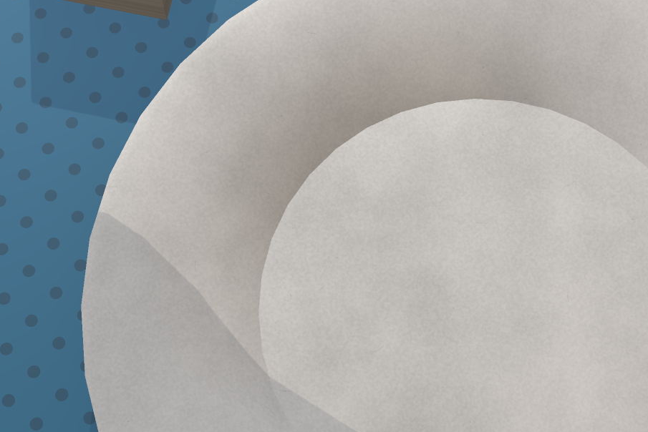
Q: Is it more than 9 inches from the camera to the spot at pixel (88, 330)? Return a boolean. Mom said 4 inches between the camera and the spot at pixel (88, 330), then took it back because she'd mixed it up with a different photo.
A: True
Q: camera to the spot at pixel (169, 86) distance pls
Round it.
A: Along the camera's viewing axis, the spot at pixel (169, 86) is 16 inches out.
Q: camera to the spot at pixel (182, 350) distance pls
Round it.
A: Seen from the camera, the spot at pixel (182, 350) lies at a depth of 15 inches.
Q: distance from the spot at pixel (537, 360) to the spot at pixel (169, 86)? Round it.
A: Going straight from the spot at pixel (537, 360) to the spot at pixel (169, 86) covers 5 inches.
